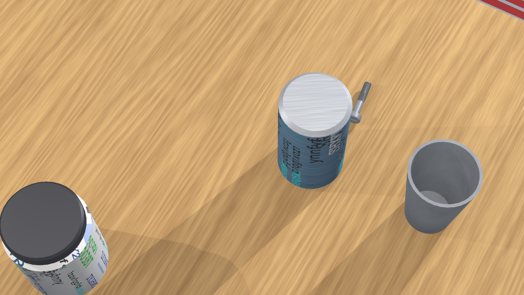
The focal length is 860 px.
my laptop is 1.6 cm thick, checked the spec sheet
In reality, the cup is 6.4 cm wide.
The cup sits 83.7 cm from the camera.
